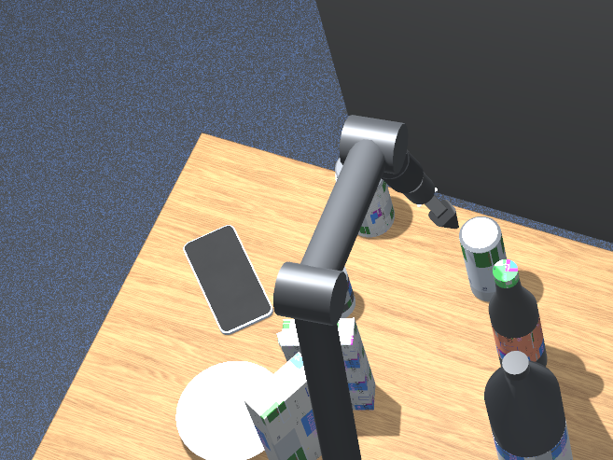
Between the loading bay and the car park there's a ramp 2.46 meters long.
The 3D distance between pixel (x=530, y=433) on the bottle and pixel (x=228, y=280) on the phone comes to 0.58 meters.
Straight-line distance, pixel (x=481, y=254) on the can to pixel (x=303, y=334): 0.59 meters.
